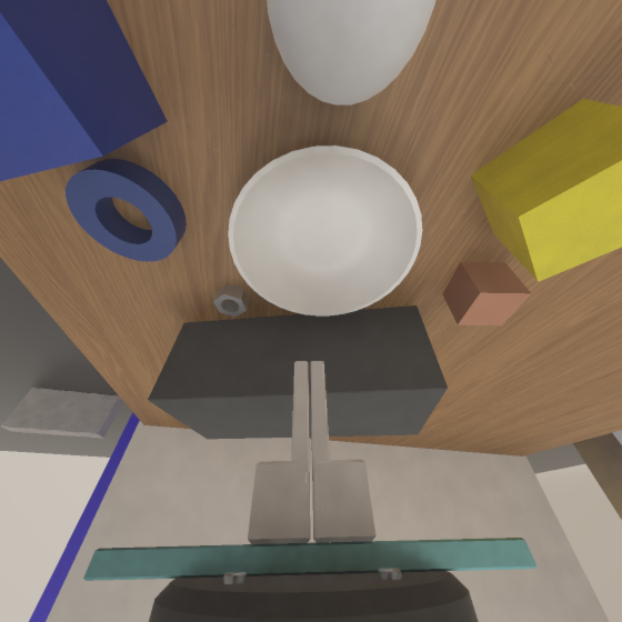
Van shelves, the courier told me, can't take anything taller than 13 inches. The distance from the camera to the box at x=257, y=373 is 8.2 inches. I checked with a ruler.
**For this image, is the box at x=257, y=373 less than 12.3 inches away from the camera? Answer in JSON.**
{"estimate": true}

